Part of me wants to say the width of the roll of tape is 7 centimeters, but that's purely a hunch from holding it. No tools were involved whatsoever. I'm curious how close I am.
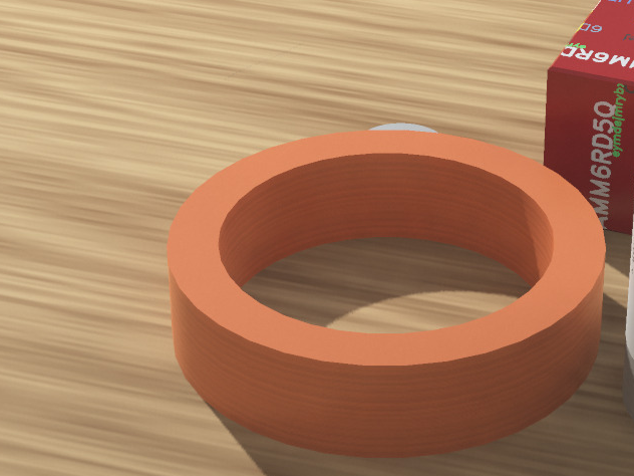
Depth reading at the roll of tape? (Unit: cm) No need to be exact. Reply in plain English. The distance from the camera to the roll of tape is 43 centimeters.
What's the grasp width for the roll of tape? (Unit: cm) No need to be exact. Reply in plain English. The roll of tape measures 10 centimeters across.
